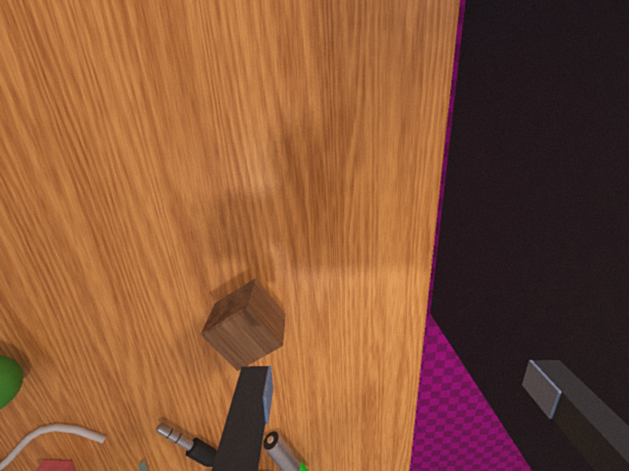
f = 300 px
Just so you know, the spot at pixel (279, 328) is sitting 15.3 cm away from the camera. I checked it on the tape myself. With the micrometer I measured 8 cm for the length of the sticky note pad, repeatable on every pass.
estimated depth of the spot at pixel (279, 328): 15.3 cm
